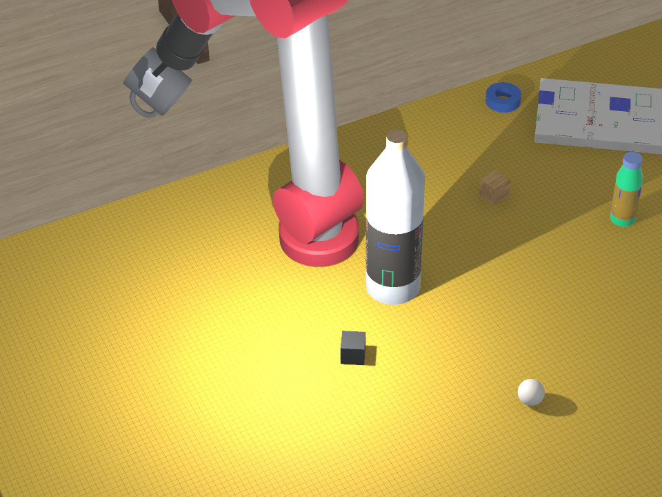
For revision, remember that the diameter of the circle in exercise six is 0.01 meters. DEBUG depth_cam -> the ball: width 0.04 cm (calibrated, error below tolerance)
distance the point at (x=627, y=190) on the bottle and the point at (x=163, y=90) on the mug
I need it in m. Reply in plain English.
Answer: 0.81 meters or so.
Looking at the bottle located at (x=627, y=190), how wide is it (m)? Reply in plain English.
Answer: Approximately 0.04 meters.
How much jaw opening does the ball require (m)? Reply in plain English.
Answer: 0.04 cm can't be right. It looks like about 0.04 meters.
